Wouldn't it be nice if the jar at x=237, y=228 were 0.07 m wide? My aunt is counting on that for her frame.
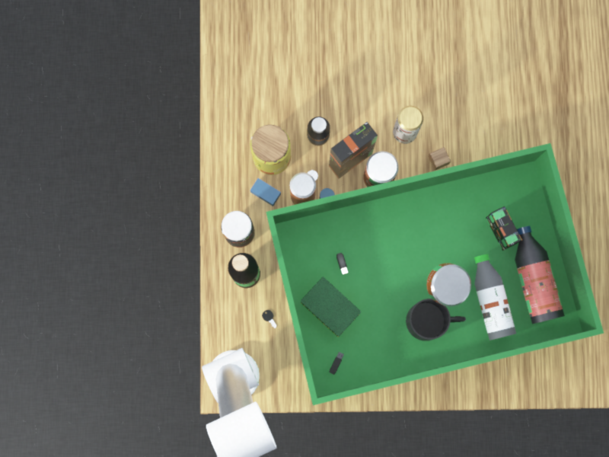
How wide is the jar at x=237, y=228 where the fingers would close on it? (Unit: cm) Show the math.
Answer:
Depth ≈ 226.8 cm
Edge pixels: (223, 234), (252, 224)
Size in pixels = √((252 - 223)² + (234 - 224)²) = 31 px
Focal length ≈ 1110 px
Real size = depth × size in pixels / focal length = 226.8 × 31 / 1110 = 6.3 cm
